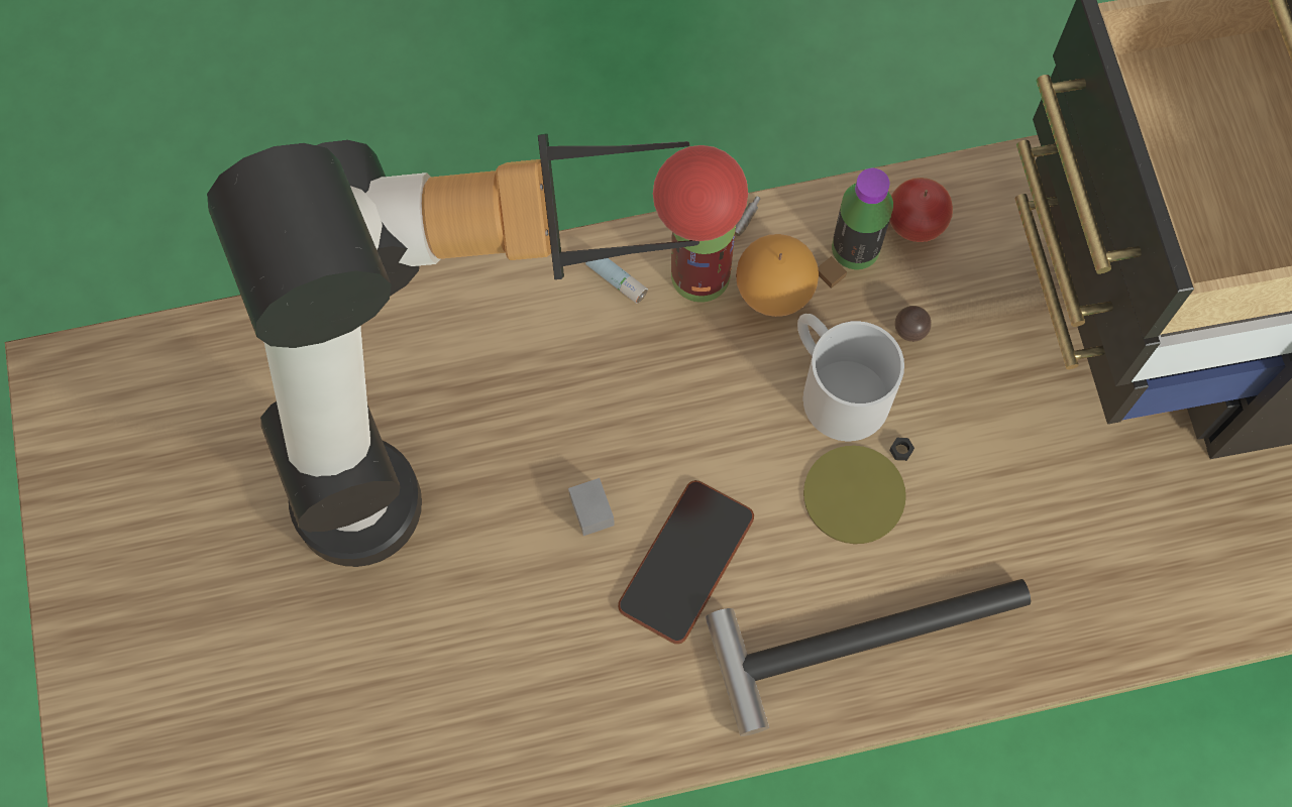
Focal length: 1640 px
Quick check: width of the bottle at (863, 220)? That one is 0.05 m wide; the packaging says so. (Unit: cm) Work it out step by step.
True size = 5.0 cm, as given
So the width is 5.0 cm.
